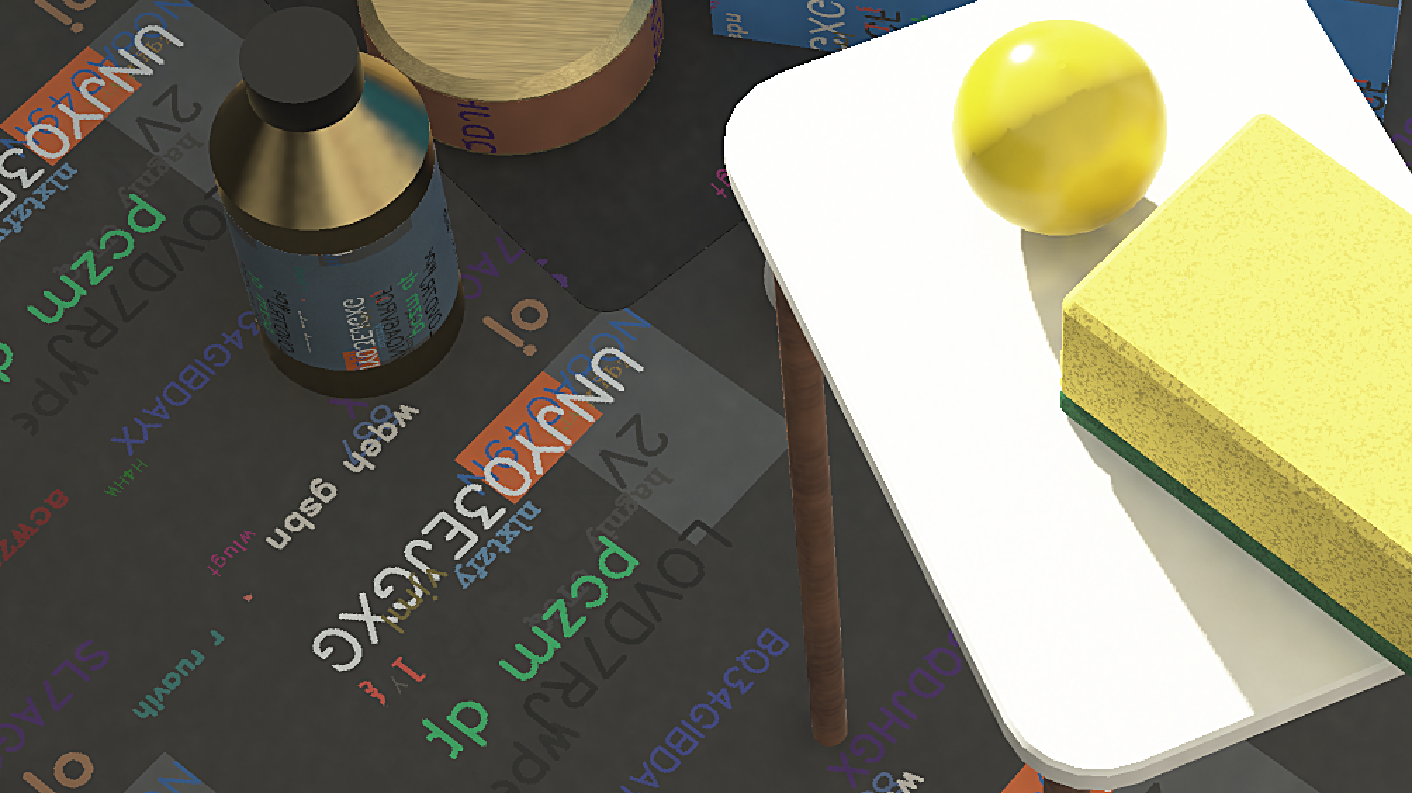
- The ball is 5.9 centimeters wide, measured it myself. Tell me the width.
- 5.9 centimeters.
